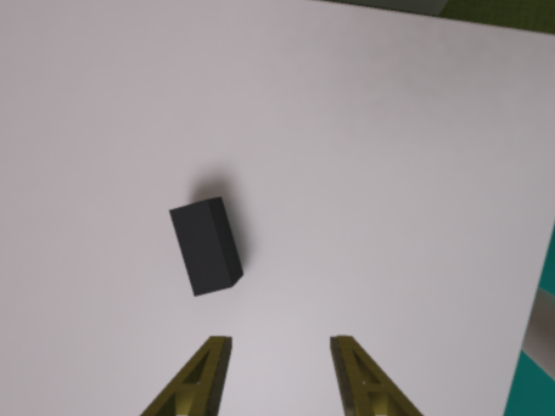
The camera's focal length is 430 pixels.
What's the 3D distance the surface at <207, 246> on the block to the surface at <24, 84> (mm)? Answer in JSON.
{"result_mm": 213}
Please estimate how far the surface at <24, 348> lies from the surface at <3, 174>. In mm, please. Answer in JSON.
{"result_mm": 154}
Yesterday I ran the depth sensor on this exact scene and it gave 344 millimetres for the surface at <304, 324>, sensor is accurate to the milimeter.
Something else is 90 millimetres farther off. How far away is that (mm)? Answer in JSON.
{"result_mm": 434}
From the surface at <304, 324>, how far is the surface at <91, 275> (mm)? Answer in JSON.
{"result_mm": 185}
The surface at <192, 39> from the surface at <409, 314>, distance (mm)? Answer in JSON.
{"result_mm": 273}
